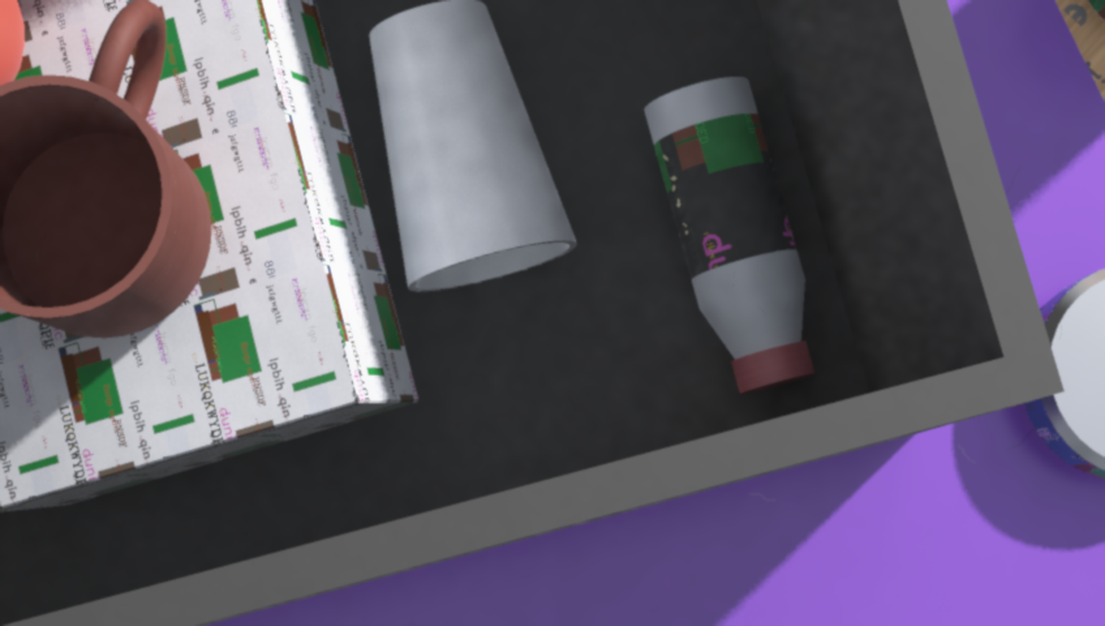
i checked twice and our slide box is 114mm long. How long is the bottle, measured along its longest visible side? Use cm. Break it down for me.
Depth ~ 71.9 cm
Edge pixels: (692, 84), (778, 384)
Apparent size = sqrt((778 - 692)**2 + (384 - 84)**2) = 312 px
Focal length ~ 1870 px
Physical size = depth * apparent size / focal length = 71.9 * 312 / 1870 = 12.0 cm
